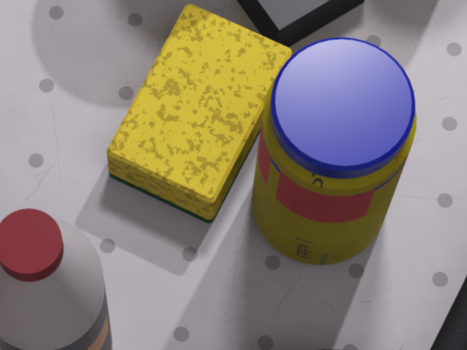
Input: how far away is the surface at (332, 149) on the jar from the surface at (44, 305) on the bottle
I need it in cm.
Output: About 15.4 cm
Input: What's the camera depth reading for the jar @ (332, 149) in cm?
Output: About 82 cm
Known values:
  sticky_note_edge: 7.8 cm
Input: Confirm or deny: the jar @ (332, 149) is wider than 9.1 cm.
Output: No
